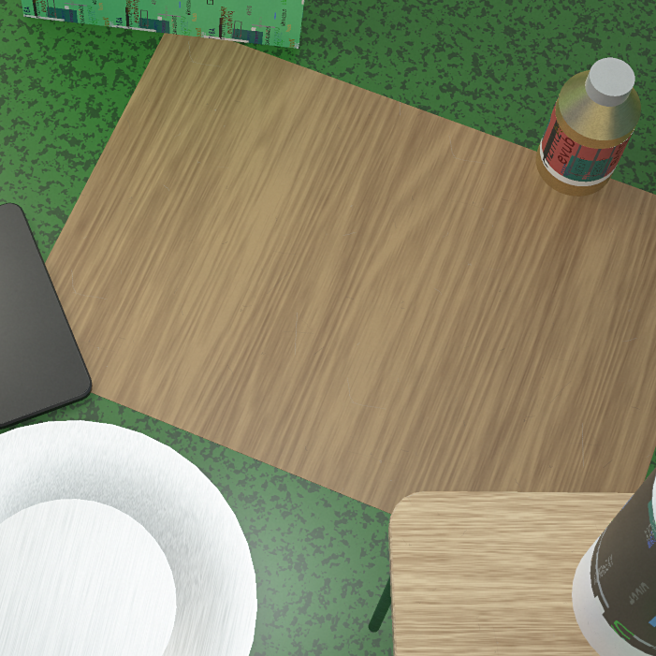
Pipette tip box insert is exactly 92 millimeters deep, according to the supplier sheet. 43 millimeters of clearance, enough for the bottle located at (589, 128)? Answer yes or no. no
